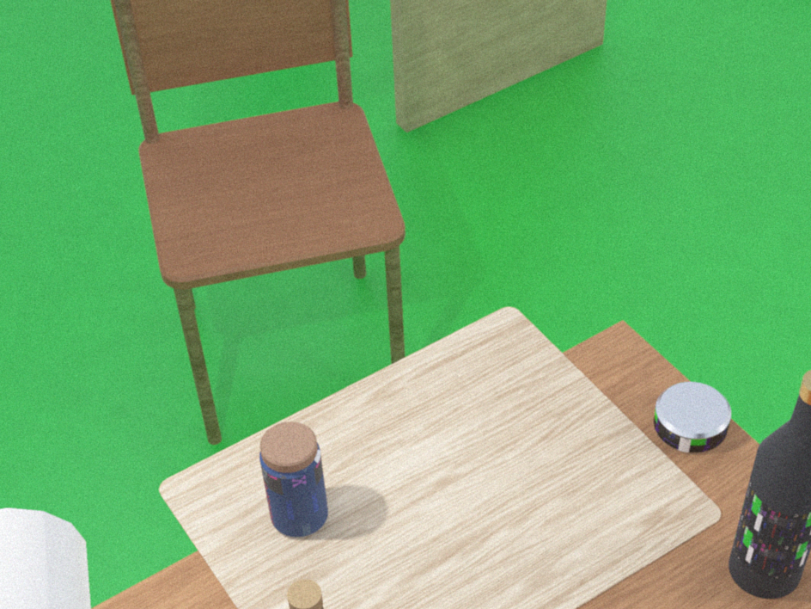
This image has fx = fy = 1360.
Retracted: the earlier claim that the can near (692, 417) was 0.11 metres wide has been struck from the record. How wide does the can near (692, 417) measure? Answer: 0.08 metres.
